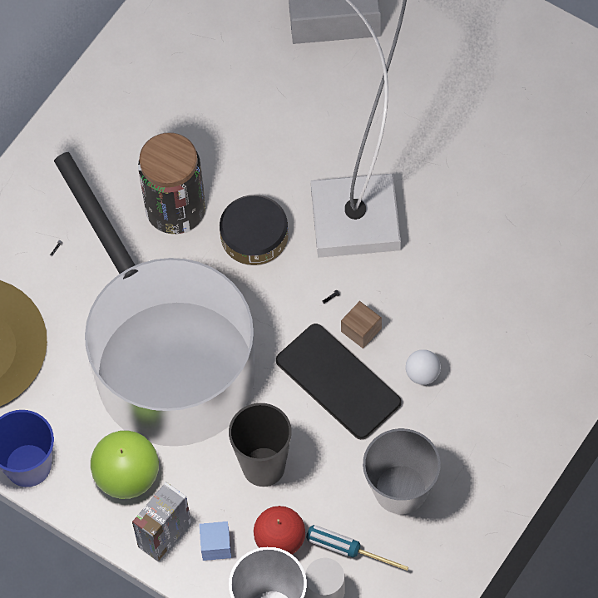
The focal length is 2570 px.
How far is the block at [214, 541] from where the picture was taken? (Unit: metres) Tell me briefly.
It's roughly 3.02 meters from the lens.

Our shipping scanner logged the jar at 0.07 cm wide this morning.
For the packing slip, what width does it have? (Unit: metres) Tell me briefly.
Roughly 0.07 meters. The 0.07 cm figure must have the wrong number or unit.

